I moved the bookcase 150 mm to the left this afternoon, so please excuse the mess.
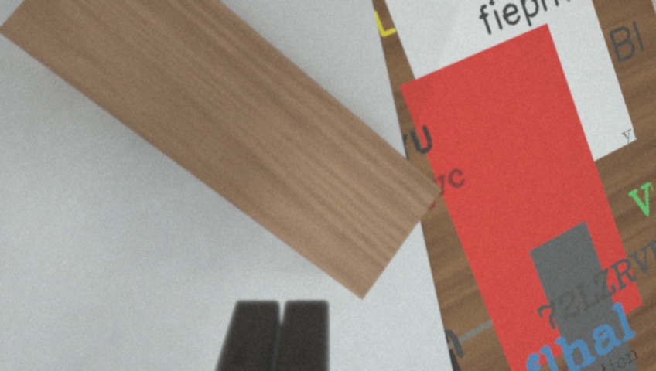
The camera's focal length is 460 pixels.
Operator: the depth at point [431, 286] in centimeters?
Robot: about 19.1 cm
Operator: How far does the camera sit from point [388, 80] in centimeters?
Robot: about 18.3 cm
